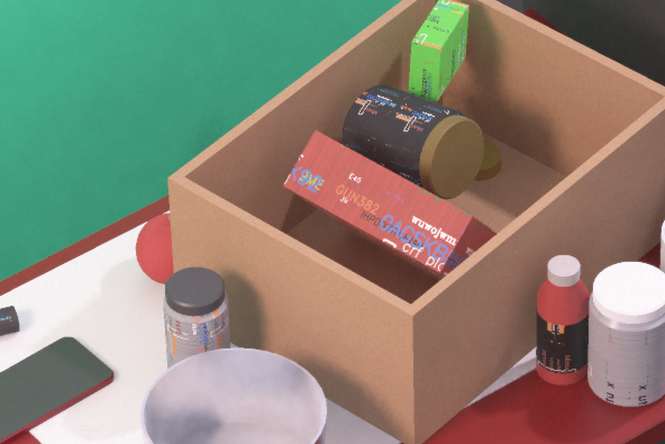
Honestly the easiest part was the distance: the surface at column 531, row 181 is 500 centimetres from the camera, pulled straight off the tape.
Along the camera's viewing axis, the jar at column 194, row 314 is 466 centimetres out.
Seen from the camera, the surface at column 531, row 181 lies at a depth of 500 centimetres.
